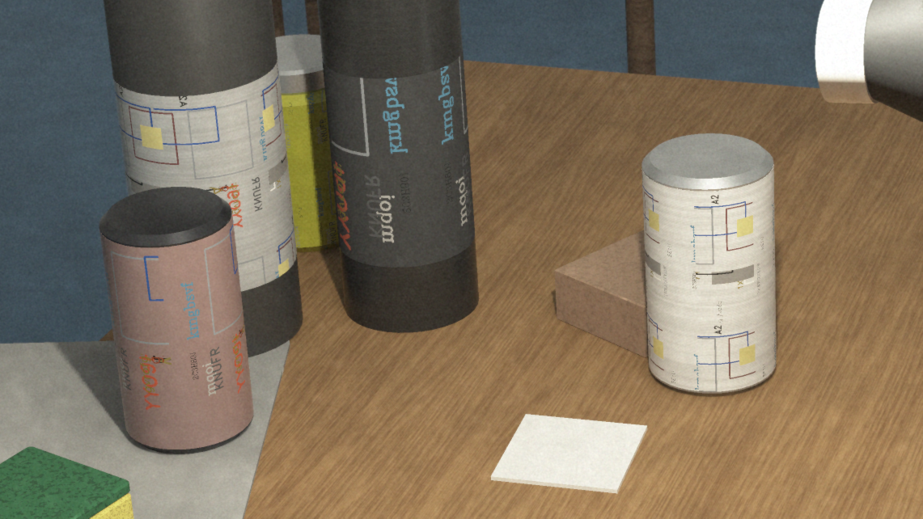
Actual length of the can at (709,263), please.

0.4 ft

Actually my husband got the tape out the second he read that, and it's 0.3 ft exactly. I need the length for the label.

0.3 ft

